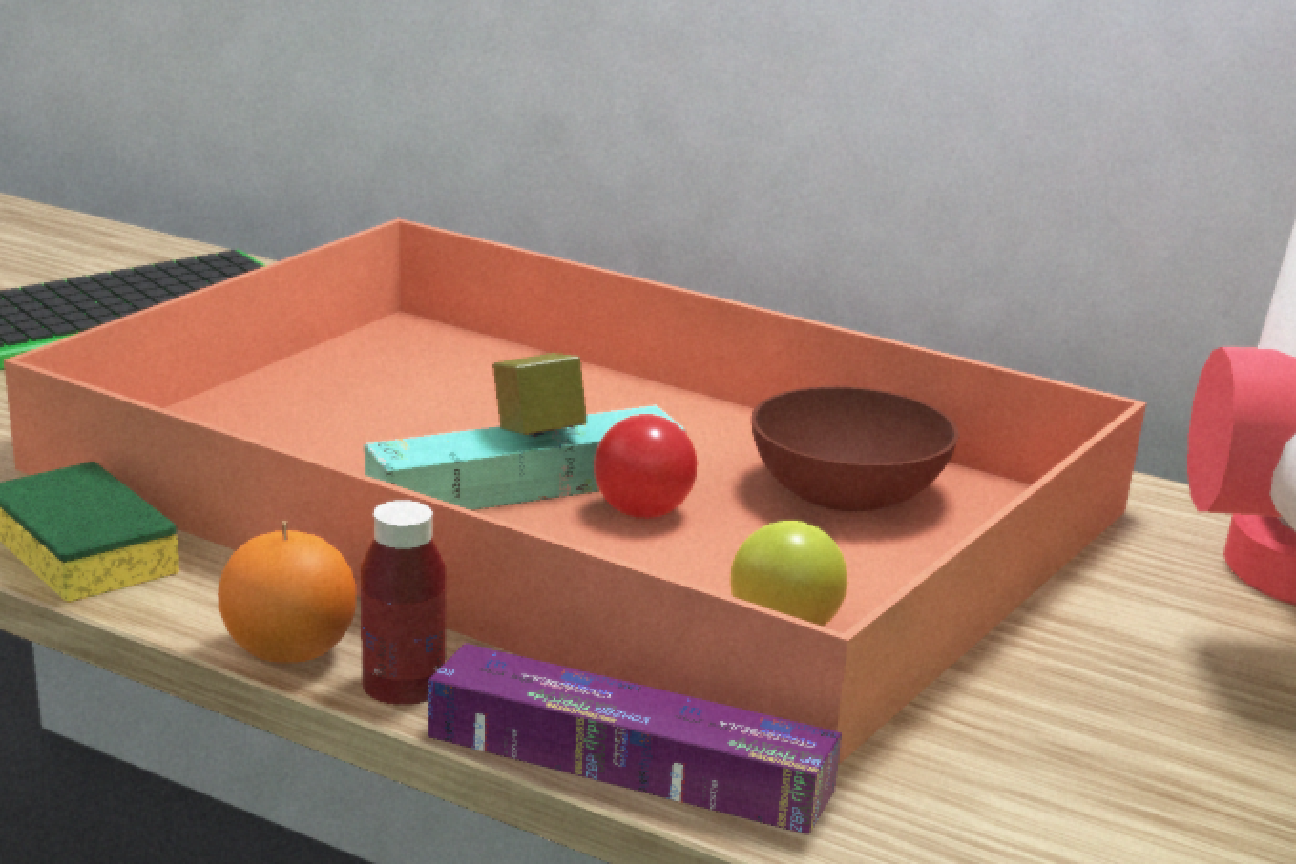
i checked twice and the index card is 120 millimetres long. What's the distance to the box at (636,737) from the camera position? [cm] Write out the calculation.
Actual span ≈ 21.0 cm
Opposite edges: (429, 684), (834, 786)
Apparent span = √((834 - 429)² + (786 - 684)²) = 418 px
Focal length ≈ 2010 px
Depth = focal length × actual span / apparent span = 2010 × 21.0 / 418 = 101.0 cm
